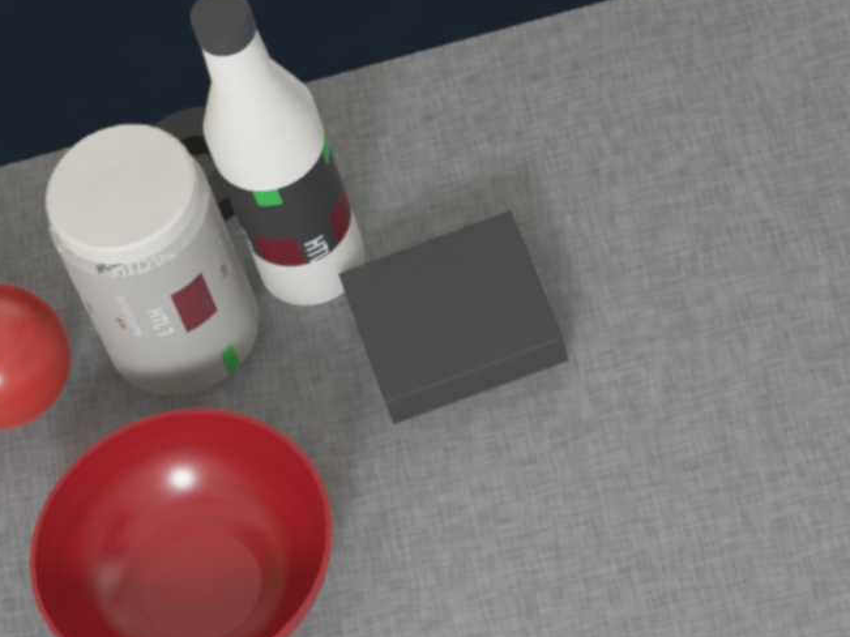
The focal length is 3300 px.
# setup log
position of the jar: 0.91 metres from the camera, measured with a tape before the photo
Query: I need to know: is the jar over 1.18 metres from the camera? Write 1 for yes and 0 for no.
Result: 0
